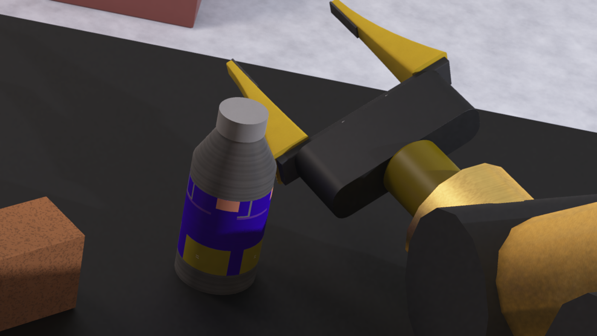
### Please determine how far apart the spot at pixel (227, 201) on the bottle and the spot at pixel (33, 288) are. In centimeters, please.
The distance is about 12.6 cm.

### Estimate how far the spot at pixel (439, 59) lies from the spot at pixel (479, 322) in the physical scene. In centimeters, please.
Looks like 22.7 cm.

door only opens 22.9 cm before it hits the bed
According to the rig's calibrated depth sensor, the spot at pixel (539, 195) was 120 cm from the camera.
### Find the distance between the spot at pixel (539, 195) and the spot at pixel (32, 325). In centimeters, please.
36.9 cm

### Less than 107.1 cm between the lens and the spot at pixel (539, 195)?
nope

